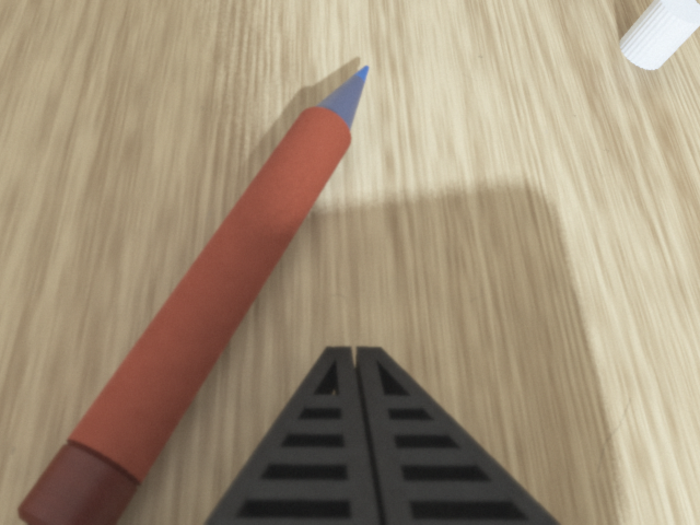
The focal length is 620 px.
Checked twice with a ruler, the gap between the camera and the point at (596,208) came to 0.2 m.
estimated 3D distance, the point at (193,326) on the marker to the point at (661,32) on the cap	0.205 m
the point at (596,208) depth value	0.2 m
